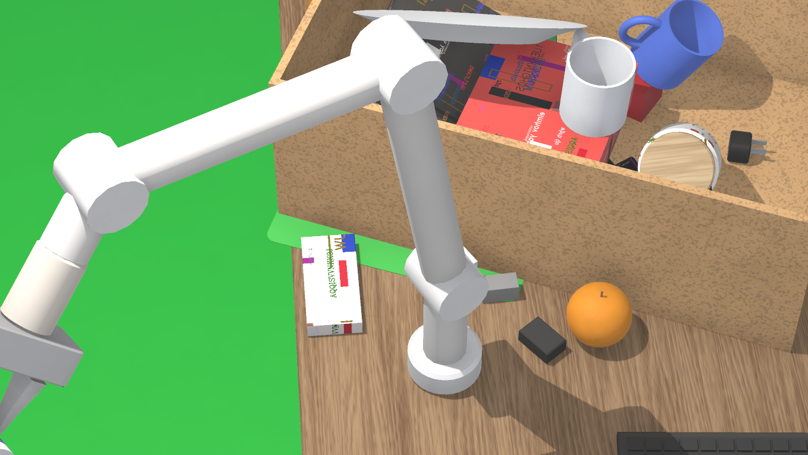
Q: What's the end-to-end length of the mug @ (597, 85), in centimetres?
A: 11
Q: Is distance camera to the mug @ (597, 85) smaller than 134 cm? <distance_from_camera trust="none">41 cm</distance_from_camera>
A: No
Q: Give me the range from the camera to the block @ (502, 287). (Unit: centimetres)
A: 232
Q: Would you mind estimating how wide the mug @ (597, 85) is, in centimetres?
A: 7
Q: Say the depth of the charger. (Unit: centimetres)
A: 243
